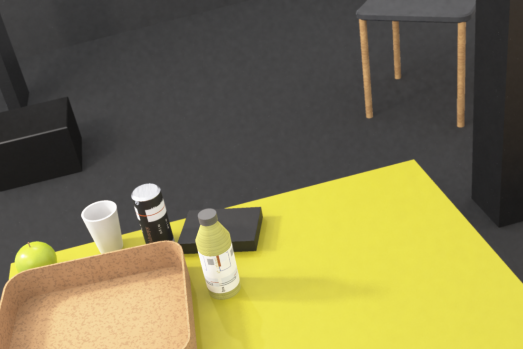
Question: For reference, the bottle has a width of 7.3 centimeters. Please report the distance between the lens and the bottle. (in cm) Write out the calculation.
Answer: Real size ≈ 7.3 cm (from the question)
Opposite edges: (199, 258), (232, 250)
Size in the image = √((232 - 199)² + (258 - 250)²) = 34 px
Focal length ≈ 680 px
Depth = focal length × real size / size in the image = 680 × 7.3 / 34 = 146.0 cm
